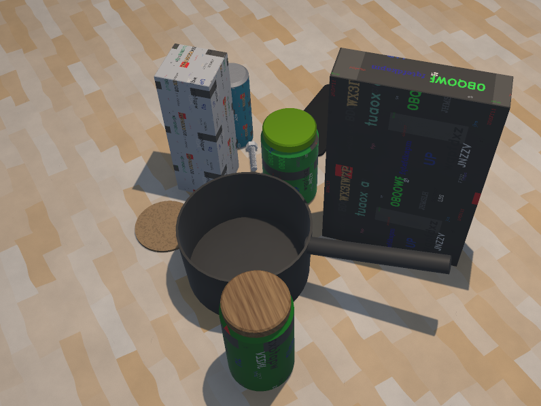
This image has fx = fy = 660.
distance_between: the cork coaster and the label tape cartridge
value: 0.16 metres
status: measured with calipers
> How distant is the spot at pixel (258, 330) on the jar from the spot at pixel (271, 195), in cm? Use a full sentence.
Taking depth into account, the spot at pixel (258, 330) on the jar and the spot at pixel (271, 195) are 26.2cm apart.
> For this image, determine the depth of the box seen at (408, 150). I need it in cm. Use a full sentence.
The camera is separated from the box seen at (408, 150) by 74cm.
